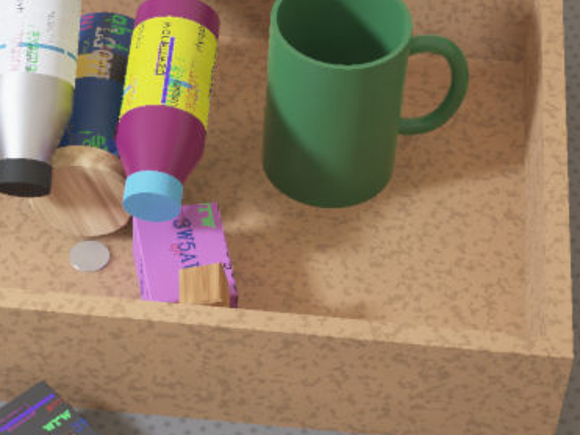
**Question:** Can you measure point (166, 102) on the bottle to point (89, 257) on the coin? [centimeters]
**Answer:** 10

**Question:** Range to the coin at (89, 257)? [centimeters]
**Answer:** 114

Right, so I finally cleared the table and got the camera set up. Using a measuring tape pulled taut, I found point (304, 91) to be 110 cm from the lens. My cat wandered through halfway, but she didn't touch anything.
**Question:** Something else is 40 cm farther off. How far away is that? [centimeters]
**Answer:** 150

